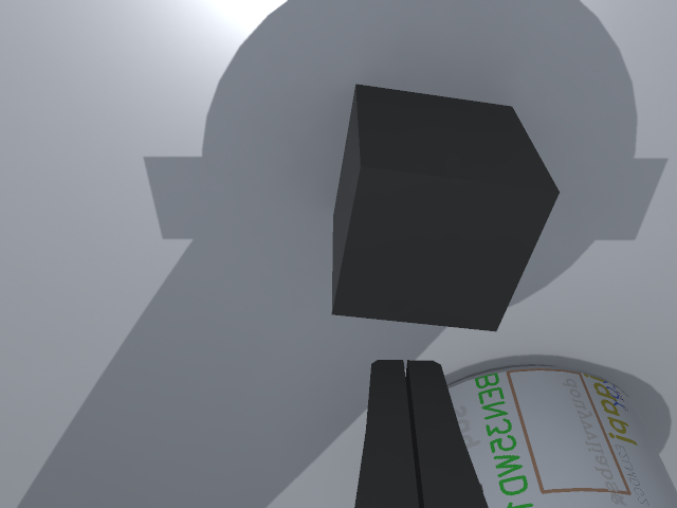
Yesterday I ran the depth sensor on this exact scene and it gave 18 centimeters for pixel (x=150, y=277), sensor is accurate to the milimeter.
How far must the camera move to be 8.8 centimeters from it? 9.2 centimeters
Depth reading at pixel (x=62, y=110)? 14.5 centimeters
